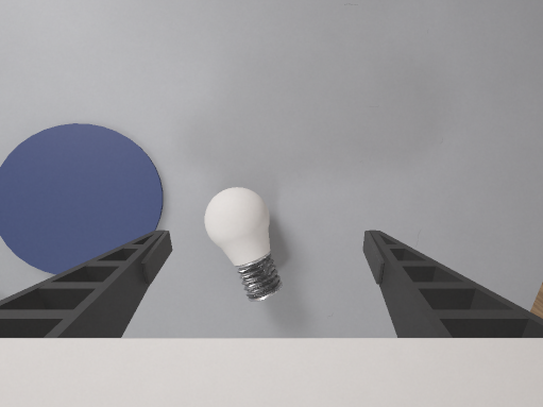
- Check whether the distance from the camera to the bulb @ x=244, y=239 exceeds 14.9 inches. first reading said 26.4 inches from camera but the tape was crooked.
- no
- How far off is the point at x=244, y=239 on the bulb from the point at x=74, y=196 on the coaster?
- roughly 4.7 inches
